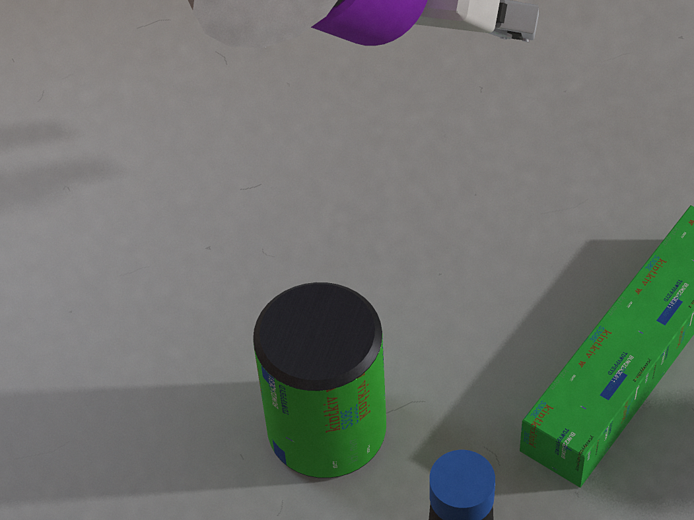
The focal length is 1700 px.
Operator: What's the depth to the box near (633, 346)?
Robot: About 1.038 metres.
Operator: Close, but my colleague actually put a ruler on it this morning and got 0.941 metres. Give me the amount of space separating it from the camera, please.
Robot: 0.941 metres.
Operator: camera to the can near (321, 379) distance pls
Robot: About 0.86 metres.
